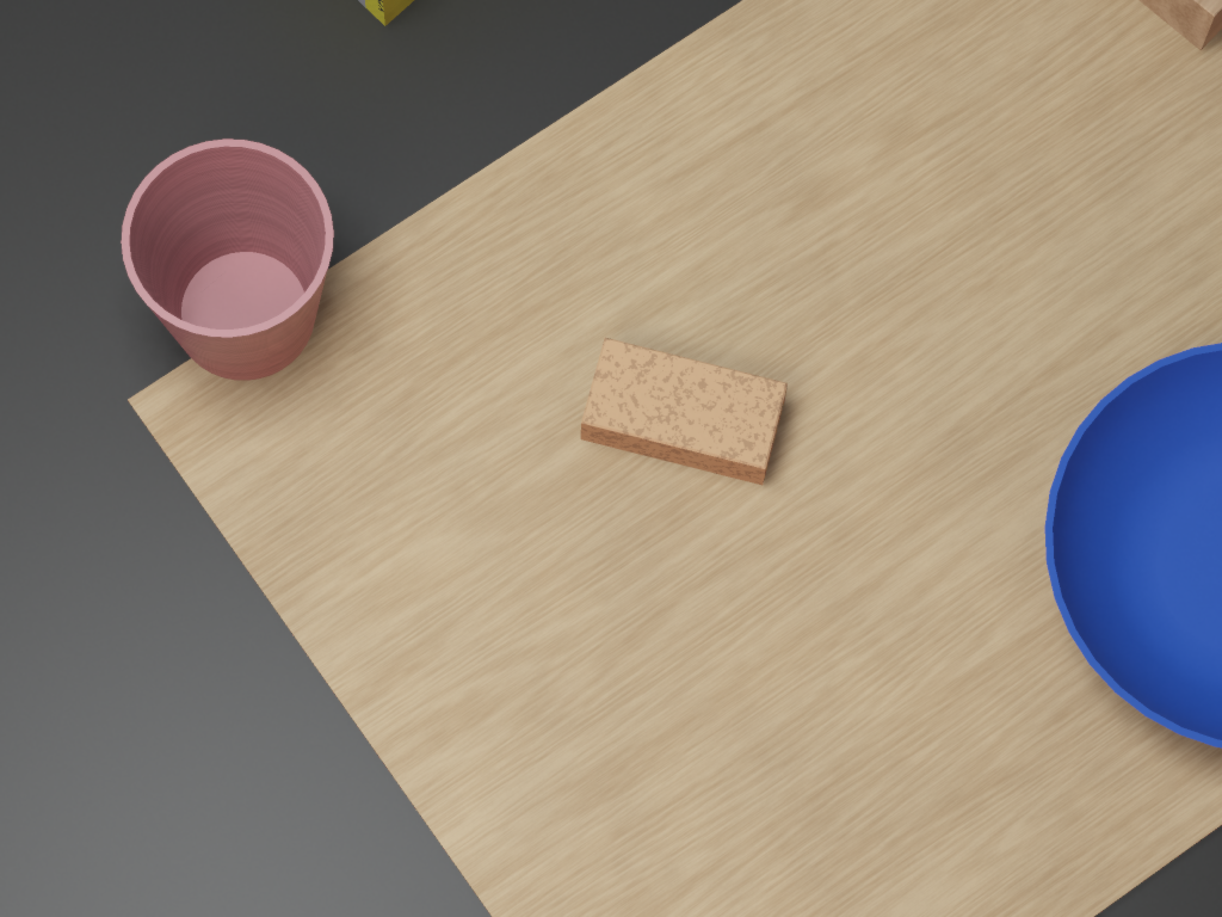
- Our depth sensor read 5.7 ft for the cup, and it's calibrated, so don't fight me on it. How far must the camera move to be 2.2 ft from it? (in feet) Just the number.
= 3.5
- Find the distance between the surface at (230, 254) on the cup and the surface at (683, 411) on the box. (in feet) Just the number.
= 0.7
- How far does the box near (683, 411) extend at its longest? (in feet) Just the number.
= 0.3
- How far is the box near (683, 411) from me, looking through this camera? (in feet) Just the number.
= 5.6
